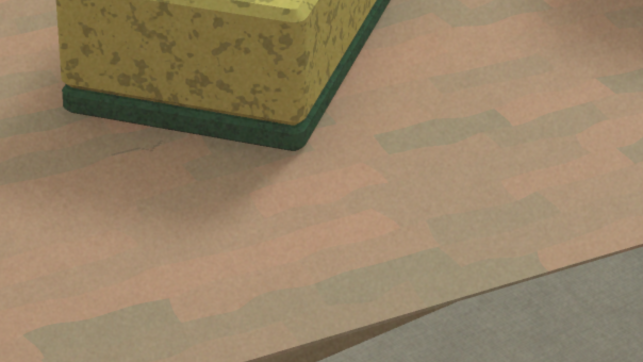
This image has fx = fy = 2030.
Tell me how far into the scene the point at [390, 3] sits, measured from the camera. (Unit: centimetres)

49.8 centimetres, roughly.

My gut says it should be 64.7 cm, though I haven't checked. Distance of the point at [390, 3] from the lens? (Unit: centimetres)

Approximately 49.8 centimetres.

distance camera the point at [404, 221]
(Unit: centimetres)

It's 41.9 centimetres away.

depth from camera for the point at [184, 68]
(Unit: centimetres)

Looks like 43.7 centimetres.

